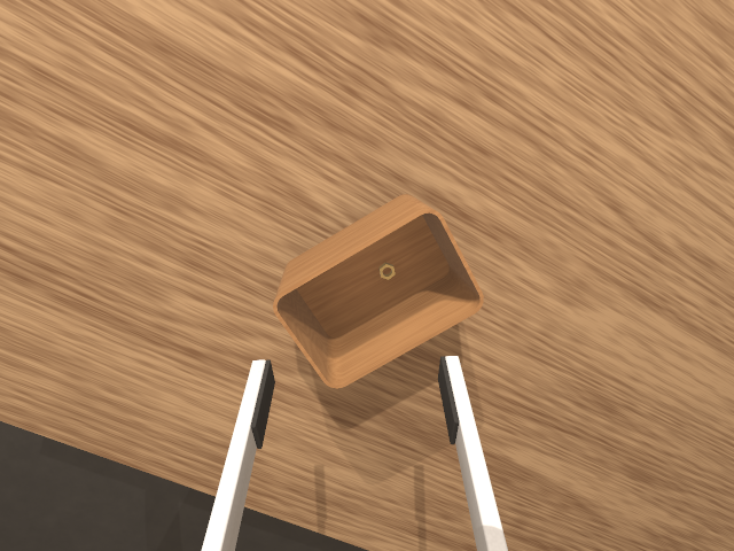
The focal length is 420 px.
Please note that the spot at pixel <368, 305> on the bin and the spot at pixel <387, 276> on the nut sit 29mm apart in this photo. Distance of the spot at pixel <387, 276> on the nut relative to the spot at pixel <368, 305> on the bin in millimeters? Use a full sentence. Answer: The 3D distance between the spot at pixel <368, 305> on the bin and the spot at pixel <387, 276> on the nut comes to 29mm.
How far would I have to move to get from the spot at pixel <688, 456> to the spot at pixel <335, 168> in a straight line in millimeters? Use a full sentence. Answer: In the real scene, the spot at pixel <688, 456> and the spot at pixel <335, 168> are separated by 432mm, point to point.
